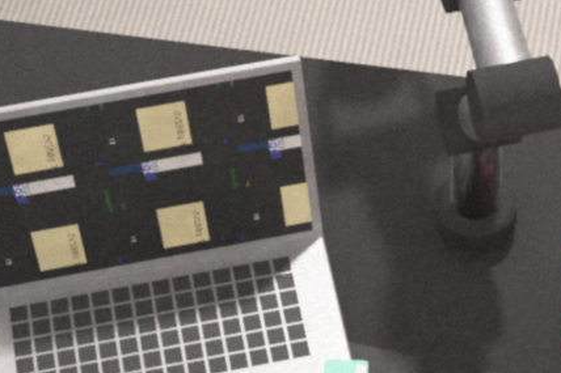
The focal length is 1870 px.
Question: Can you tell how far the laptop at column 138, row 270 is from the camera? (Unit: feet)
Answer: Around 5.8 feet

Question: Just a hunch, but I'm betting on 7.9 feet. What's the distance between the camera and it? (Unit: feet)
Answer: Around 5.8 feet

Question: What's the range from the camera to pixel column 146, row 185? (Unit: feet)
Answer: Around 5.6 feet

